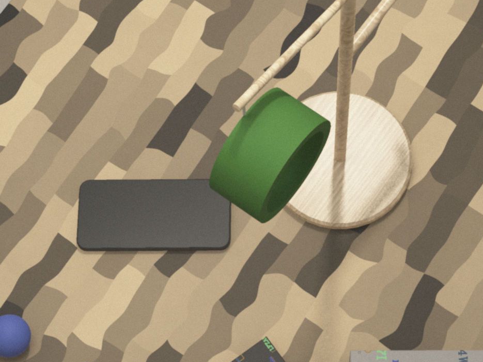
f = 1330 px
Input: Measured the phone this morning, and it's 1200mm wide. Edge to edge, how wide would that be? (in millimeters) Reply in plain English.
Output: About 77mm, going by the photo. Is 1200mm a typo?
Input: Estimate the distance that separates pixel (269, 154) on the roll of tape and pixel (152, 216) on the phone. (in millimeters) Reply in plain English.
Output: I'd say 419mm.
